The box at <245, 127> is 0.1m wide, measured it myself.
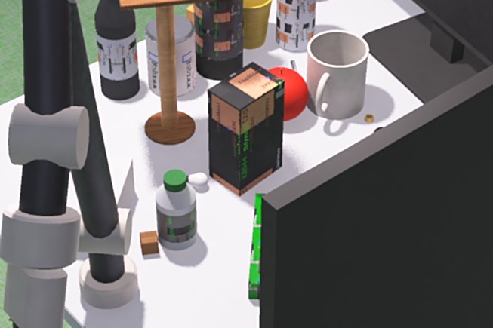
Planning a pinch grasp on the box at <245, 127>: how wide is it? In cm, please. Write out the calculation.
Physical span = 10.0 cm (given)
There's nothing to calculate: the width is 10.0 cm.
